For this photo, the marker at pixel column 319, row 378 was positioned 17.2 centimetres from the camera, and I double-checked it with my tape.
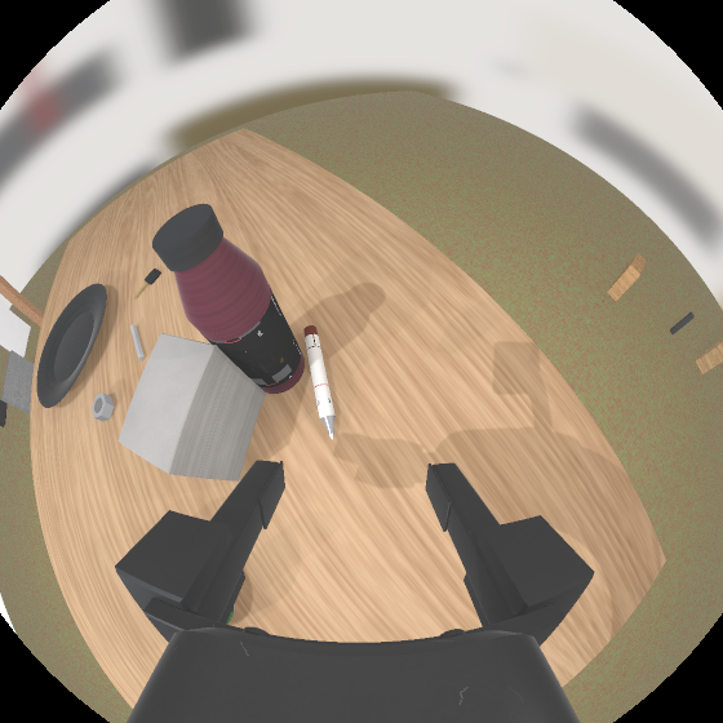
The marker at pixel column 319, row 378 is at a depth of 17.2 centimetres.
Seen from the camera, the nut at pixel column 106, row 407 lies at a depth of 16.8 centimetres.
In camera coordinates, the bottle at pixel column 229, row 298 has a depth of 9.6 centimetres.
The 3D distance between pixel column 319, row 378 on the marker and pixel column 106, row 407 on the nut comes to 20.4 centimetres.
